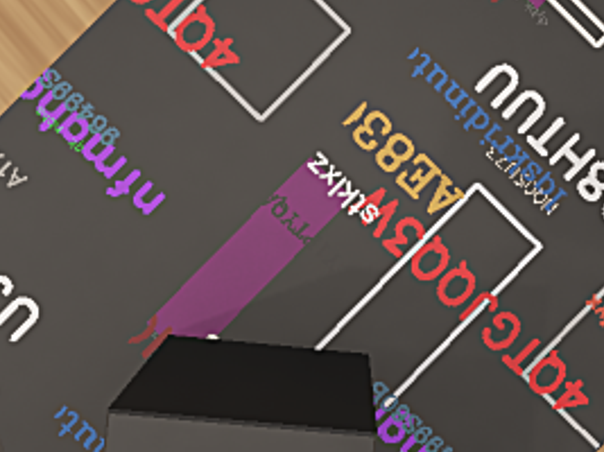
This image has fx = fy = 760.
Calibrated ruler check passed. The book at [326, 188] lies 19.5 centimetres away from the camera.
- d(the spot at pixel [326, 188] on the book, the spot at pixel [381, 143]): 1.8 centimetres
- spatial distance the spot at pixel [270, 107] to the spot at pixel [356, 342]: 6.4 centimetres
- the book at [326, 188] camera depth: 19.5 centimetres
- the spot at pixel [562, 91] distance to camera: 18.8 centimetres
